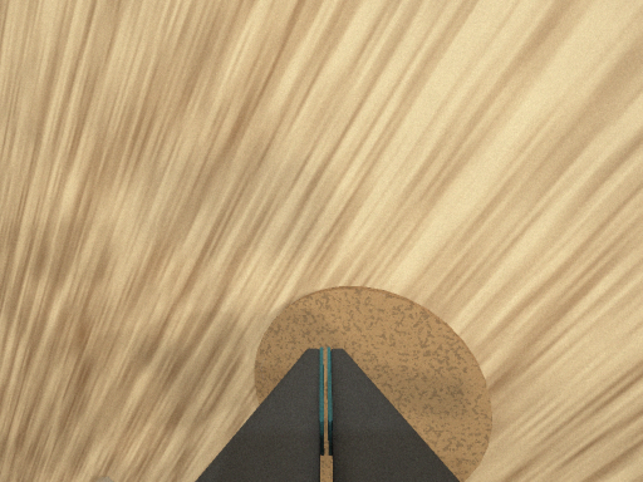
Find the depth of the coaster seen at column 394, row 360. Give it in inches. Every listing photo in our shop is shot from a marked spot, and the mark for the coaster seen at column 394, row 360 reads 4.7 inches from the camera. 4.7 inches.
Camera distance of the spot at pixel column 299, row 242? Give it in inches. Around 4.9 inches.
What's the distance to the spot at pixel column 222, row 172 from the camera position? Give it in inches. Around 5.1 inches.
